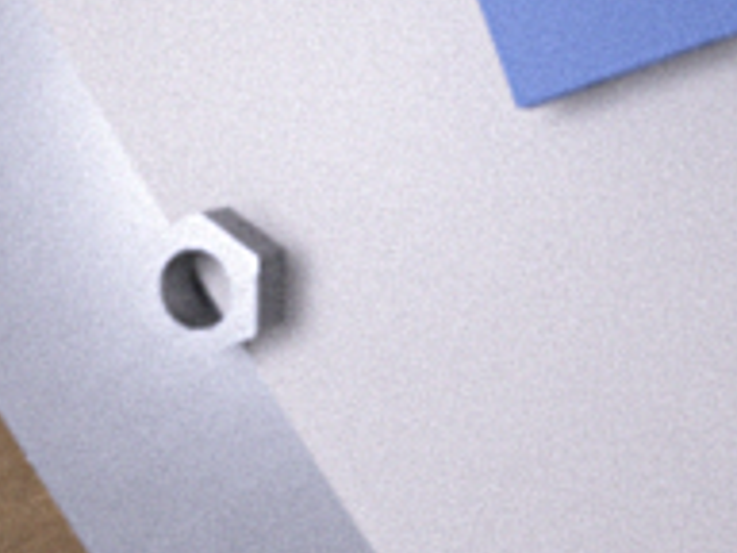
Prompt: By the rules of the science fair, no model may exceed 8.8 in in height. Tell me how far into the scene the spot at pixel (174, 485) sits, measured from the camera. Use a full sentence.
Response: The distance from the camera to the spot at pixel (174, 485) is 14.5 in.

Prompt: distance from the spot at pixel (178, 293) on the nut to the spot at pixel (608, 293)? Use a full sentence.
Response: The segment joining the spot at pixel (178, 293) on the nut and the spot at pixel (608, 293) has a length of 5 in.

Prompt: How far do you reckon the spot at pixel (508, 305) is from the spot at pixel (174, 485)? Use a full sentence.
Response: A straight line from the spot at pixel (508, 305) to the spot at pixel (174, 485) would be 5 in long.

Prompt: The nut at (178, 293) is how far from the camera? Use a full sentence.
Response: The nut at (178, 293) is at a depth of 13.5 in.

